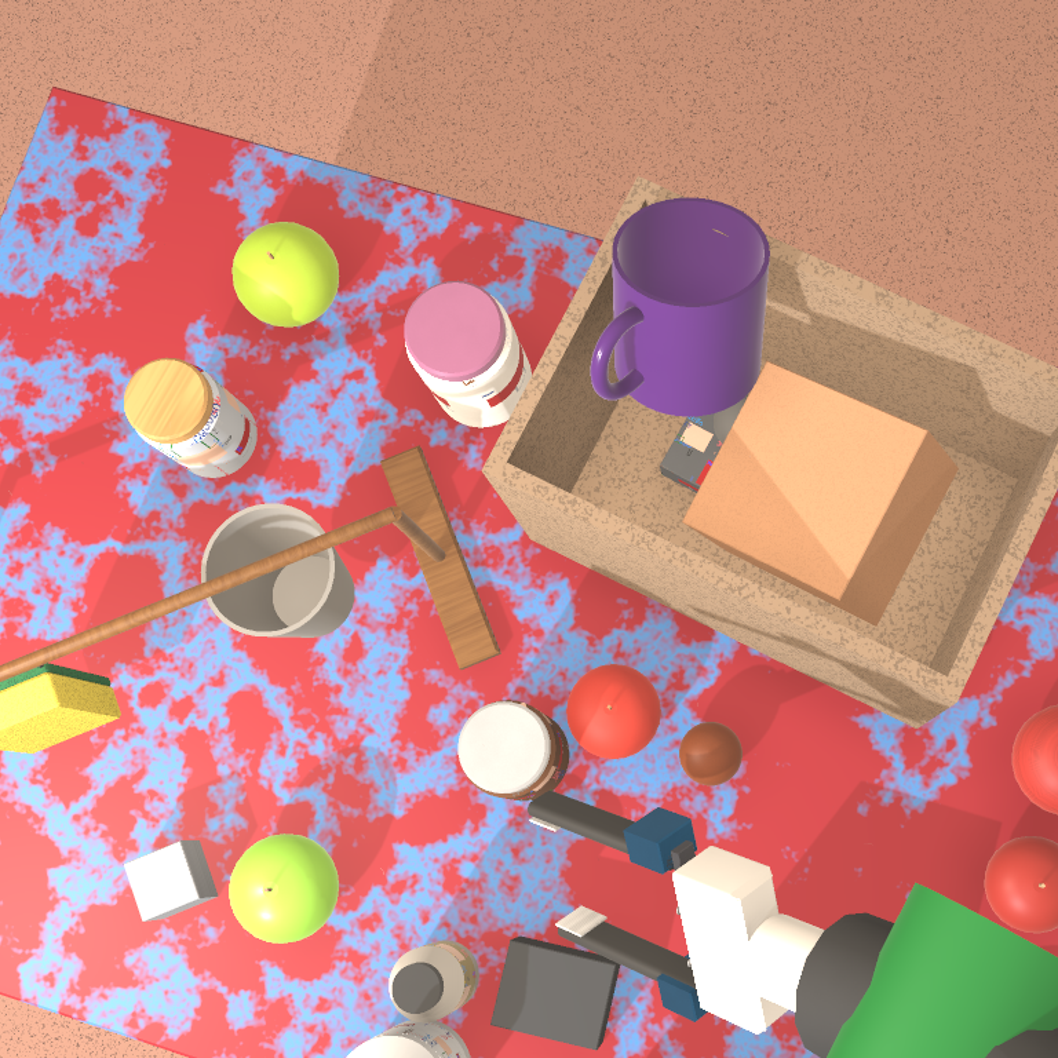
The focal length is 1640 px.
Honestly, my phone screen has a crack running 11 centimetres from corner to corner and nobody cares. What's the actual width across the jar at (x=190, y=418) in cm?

About 5.8 centimeters.

